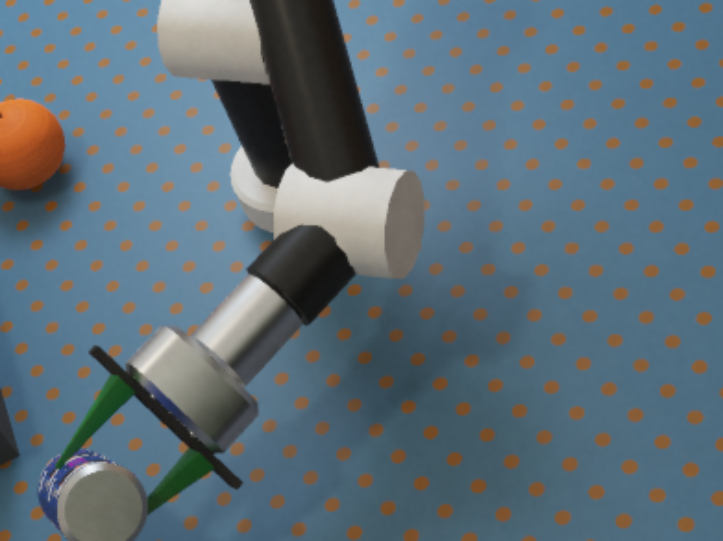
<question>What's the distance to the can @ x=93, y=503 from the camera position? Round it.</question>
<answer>~100 cm</answer>
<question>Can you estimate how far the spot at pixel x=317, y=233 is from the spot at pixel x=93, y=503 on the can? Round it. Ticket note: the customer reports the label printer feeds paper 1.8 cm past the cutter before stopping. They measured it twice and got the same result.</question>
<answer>~22 cm</answer>
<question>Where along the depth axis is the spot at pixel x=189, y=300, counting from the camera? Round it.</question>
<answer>~127 cm</answer>
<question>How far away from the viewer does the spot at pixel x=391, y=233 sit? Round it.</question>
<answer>~108 cm</answer>
